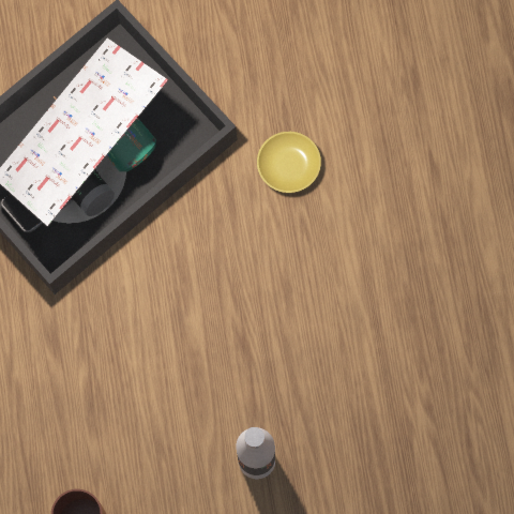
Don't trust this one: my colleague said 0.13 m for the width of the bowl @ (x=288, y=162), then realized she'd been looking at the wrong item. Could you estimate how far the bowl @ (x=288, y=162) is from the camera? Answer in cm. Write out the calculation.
Physical span ≈ 10.5 cm
Endpoints: (257, 162), (320, 162)
Span in pixels = 320 - 257 = 63 px
Focal length ≈ 2070 px
Depth = focal length · physical span / span in pixels = 2070 · 10.5 / 63 = 345.0 cm
